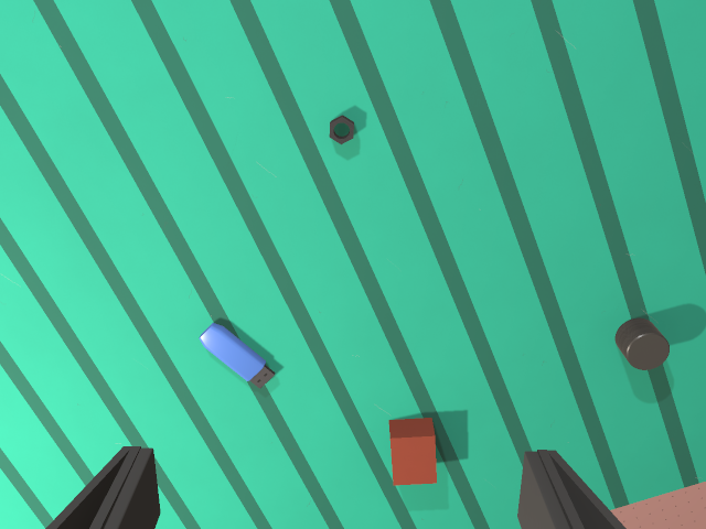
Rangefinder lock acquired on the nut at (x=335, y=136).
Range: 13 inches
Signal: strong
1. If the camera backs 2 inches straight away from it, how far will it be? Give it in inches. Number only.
15
